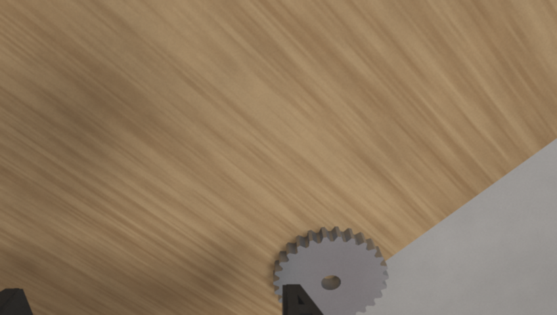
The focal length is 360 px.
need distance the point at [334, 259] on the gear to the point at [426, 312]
7.2 cm

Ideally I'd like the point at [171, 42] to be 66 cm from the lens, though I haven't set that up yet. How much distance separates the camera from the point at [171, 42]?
12.9 cm

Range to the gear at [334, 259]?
16.6 cm

